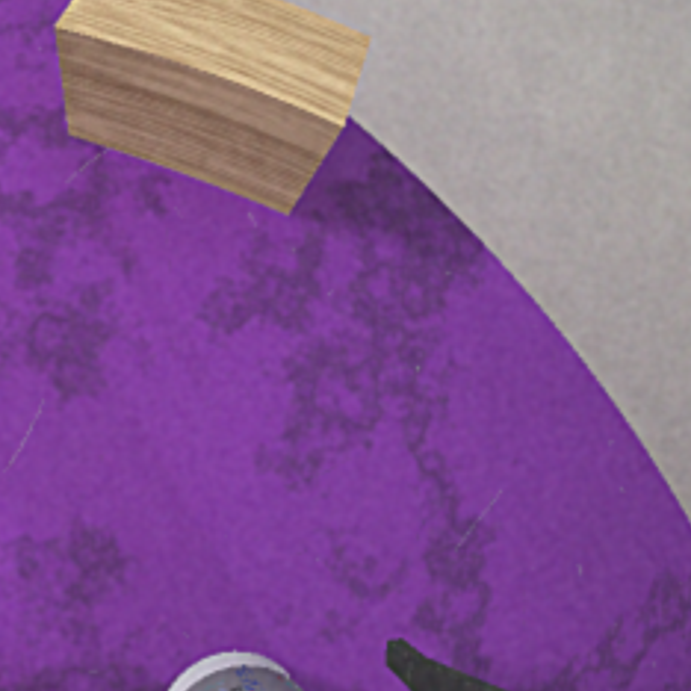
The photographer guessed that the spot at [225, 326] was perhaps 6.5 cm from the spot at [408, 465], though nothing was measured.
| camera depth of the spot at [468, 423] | 21.9 cm |
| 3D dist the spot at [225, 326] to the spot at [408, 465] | 7.9 cm |
